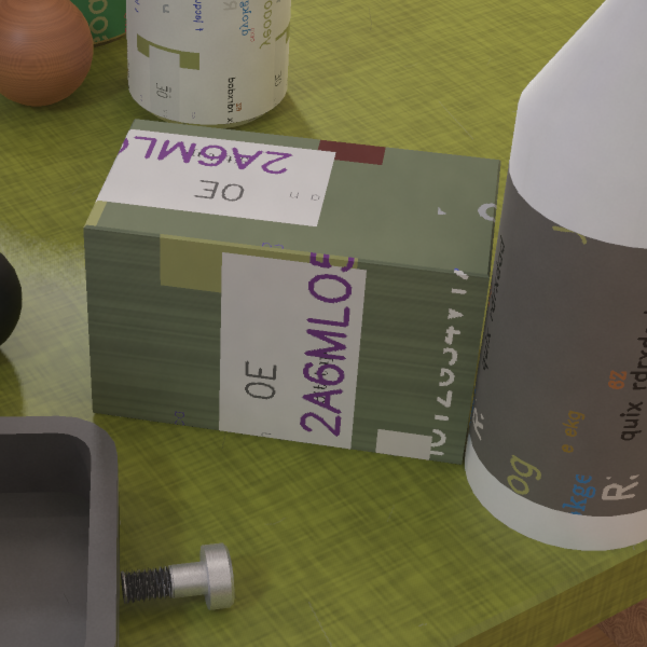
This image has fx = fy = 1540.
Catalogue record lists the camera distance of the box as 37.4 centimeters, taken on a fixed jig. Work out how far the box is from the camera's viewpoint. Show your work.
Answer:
Depth ≈ 37.4 cm (as stated)
There's nothing to calculate: the depth is 37.4 cm.
